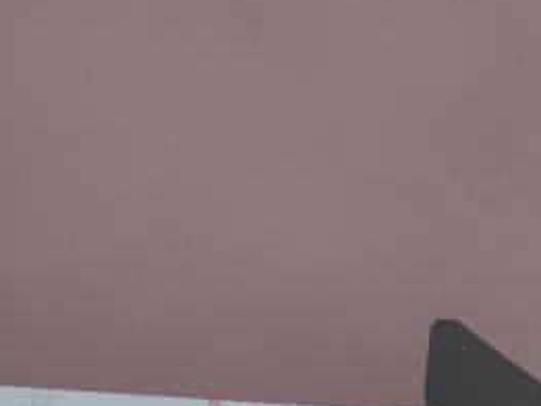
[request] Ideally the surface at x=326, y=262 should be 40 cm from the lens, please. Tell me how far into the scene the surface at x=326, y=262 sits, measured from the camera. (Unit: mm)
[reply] 195mm.
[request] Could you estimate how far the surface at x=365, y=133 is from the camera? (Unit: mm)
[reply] 190mm.
